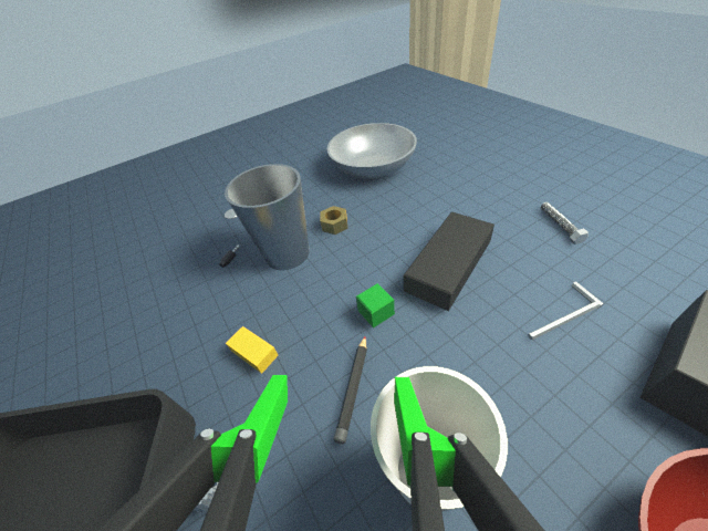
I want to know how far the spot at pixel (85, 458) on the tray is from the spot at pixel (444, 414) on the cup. around 276mm
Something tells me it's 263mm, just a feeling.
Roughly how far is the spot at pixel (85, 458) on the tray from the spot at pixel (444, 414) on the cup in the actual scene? around 276mm
